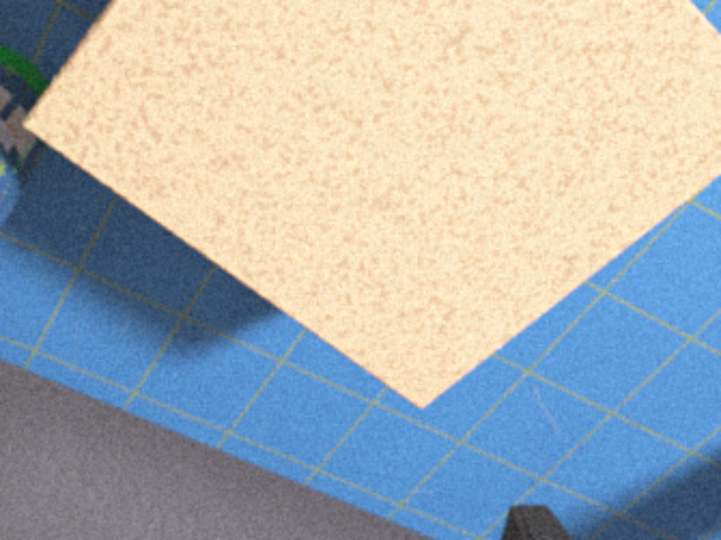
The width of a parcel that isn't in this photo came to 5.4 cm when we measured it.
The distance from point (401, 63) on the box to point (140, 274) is 16 cm.
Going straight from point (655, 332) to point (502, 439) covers 8 cm.
